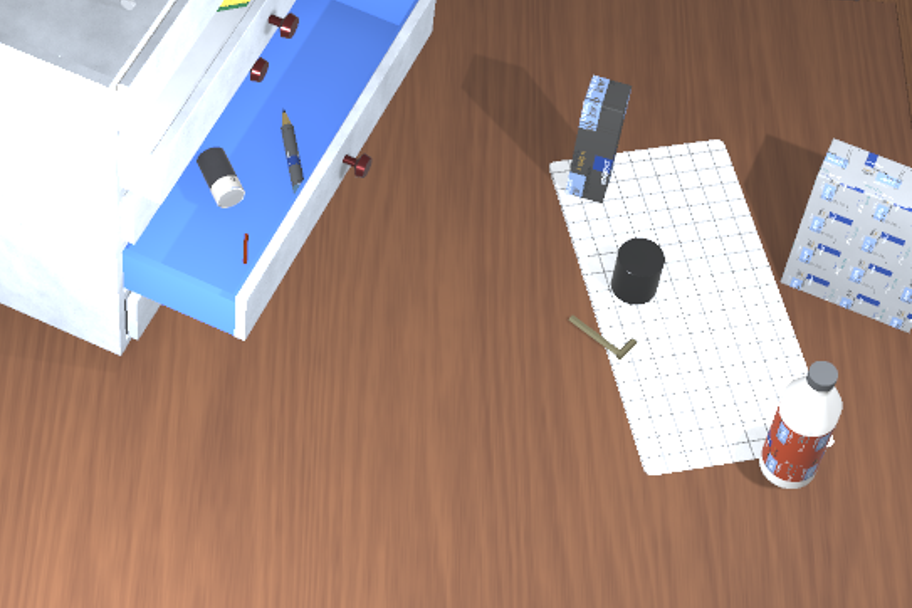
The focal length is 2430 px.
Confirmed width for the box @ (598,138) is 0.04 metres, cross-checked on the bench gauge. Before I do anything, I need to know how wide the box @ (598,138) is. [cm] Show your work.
Physical span = 4.0 cm (from the question)
There's nothing to calculate: the width is 4.0 cm.
